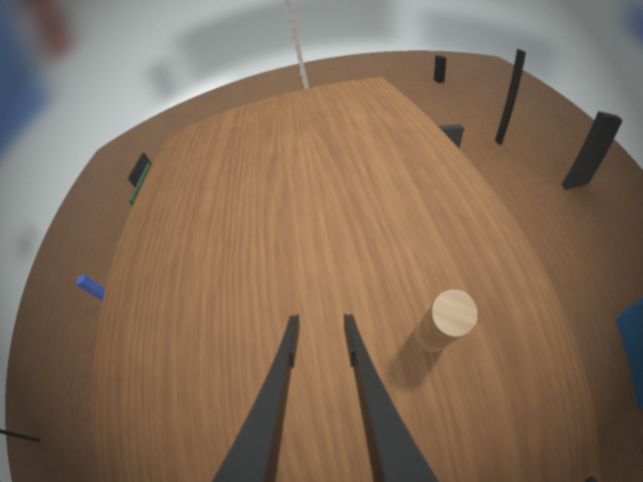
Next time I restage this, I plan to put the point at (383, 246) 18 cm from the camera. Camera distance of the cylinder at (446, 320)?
14.1 cm.
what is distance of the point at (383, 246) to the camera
25 cm.
